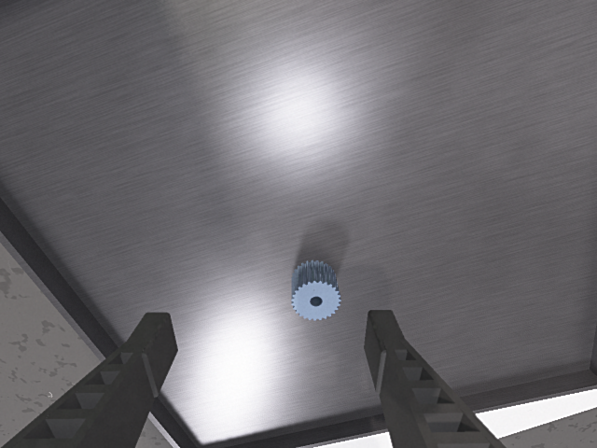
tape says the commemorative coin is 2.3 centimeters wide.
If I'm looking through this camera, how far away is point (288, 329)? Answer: About 17.7 centimeters
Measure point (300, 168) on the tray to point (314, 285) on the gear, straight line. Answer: About 5.6 centimeters
